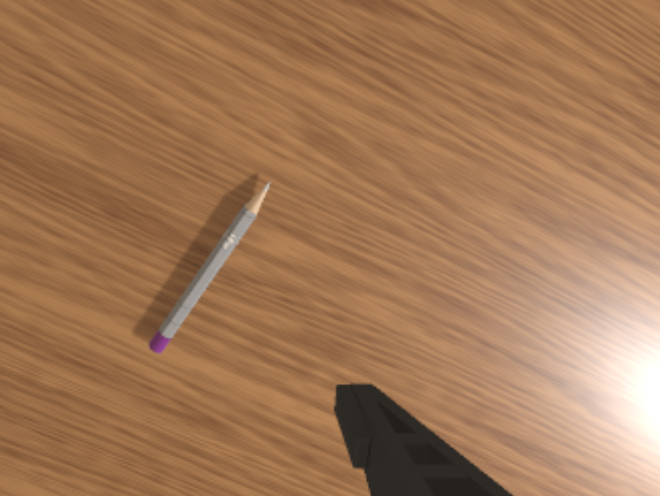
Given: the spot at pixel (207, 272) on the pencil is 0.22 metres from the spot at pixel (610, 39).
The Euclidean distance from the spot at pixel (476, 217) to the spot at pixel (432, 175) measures 0.034 metres.
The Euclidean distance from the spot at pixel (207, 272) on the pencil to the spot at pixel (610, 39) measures 0.22 metres.
